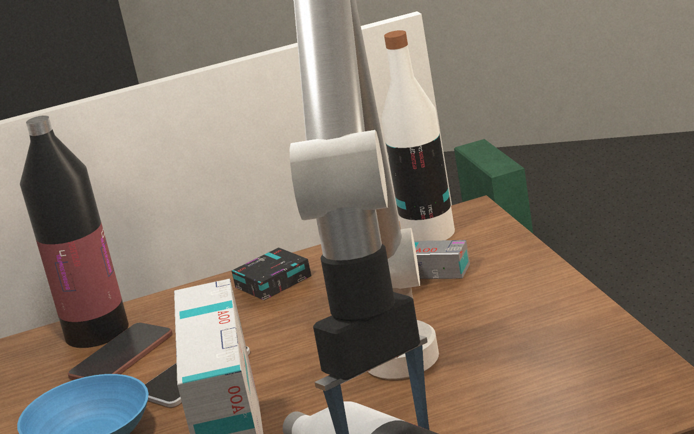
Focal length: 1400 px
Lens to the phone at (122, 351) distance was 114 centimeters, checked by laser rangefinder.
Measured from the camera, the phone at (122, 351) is 114 centimeters away.
